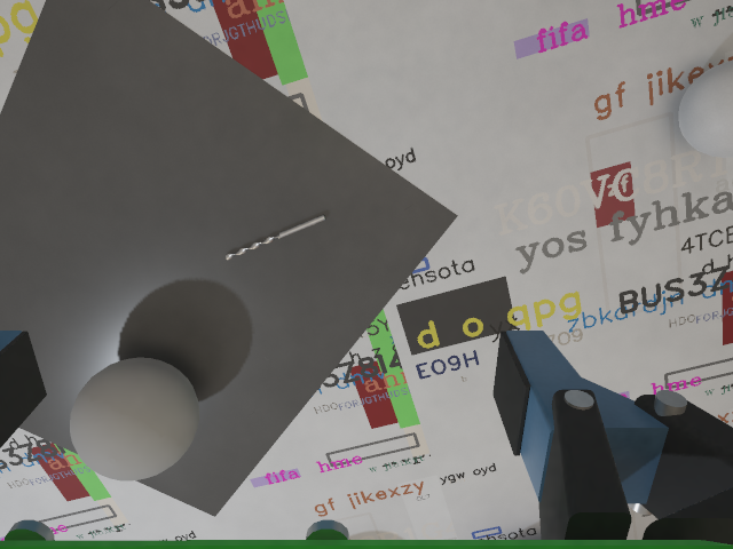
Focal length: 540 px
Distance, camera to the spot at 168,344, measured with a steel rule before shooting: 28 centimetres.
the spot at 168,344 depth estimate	28 centimetres.
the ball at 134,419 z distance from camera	23.7 centimetres.
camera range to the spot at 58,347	28 centimetres.
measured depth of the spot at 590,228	25.5 centimetres.
